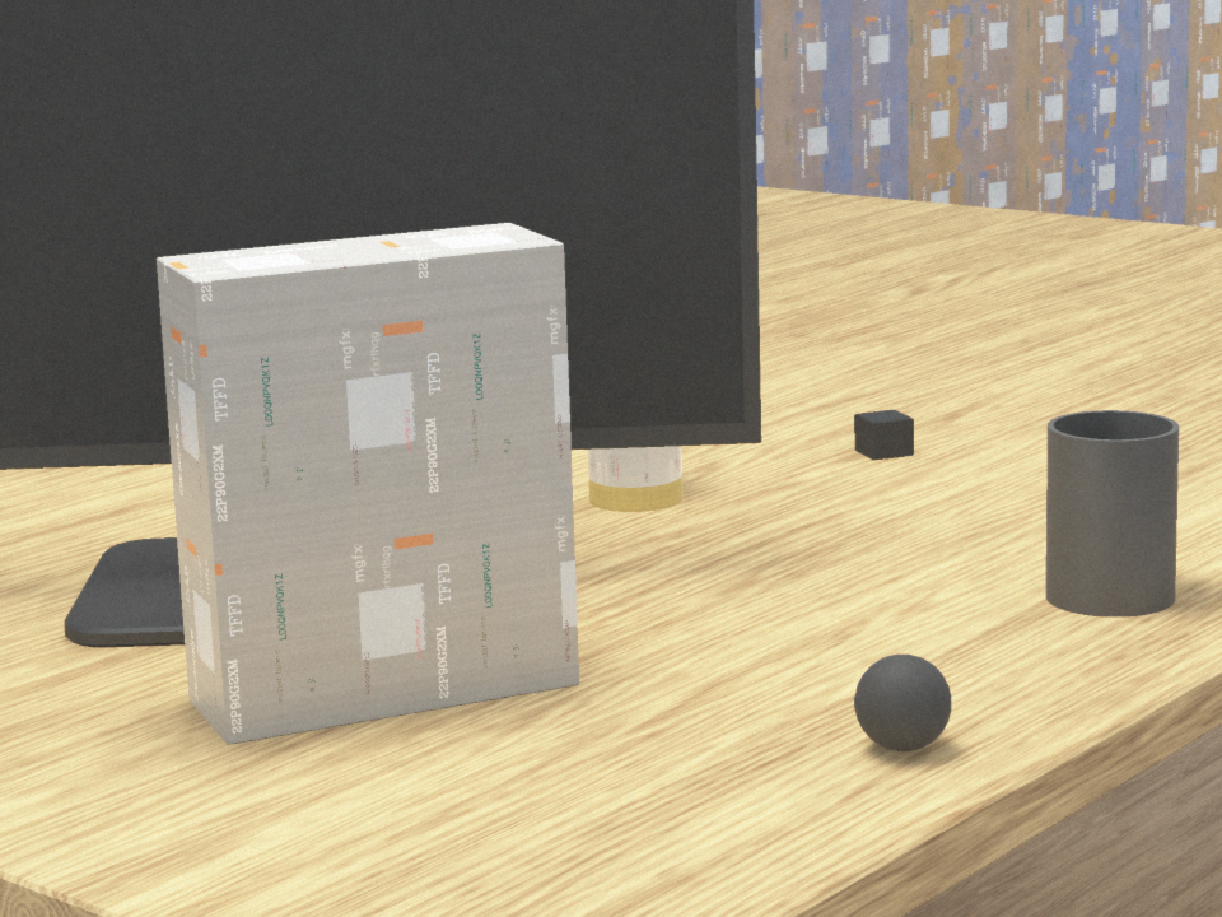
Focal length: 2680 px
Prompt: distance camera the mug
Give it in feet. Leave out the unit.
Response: 4.4

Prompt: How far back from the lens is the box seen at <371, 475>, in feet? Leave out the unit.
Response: 4

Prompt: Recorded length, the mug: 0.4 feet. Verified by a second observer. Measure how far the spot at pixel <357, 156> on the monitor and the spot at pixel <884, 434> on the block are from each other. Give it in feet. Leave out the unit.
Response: 1.6

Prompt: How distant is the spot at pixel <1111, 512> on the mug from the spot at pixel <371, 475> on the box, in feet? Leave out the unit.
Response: 1.4

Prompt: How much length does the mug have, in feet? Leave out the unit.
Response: 0.4

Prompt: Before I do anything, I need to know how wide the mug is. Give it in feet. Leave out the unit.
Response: 0.2

